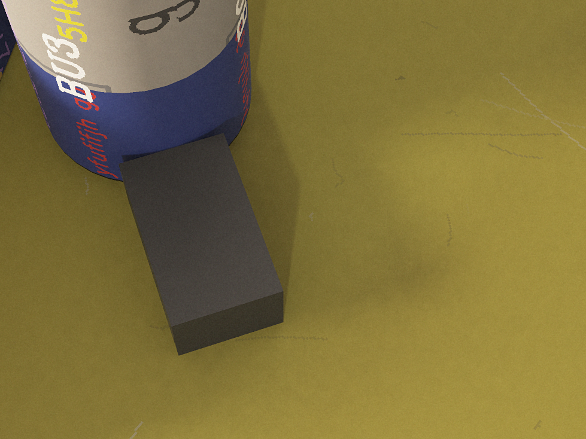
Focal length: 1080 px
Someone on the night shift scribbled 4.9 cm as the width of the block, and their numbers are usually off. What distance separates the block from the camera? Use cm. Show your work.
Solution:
True span ≈ 3.2 cm
Endpoints: (148, 260), (258, 224)
Span in pixels = √((258 - 148)² + (260 - 224)²) = 116 px
Distance = focal length · true span / span in pixels = 1080 · 3.2 / 116 = 29.8 cm
